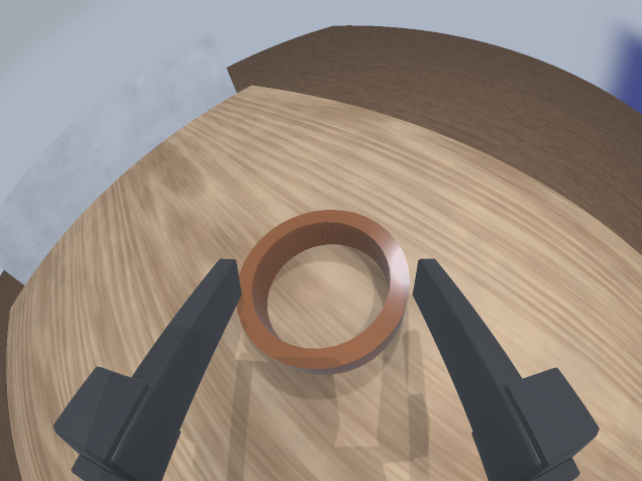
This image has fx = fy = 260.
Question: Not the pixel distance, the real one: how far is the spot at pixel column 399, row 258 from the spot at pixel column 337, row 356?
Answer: Looks like 6 centimetres.

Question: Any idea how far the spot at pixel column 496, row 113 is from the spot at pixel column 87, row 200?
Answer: 222.9 centimetres

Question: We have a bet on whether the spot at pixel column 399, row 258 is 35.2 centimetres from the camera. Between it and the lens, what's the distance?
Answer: About 13.6 centimetres from the camera.

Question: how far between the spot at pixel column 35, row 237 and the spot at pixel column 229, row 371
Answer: It's about 57.3 centimetres.

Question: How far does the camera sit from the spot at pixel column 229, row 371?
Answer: Its depth is about 14 centimetres.

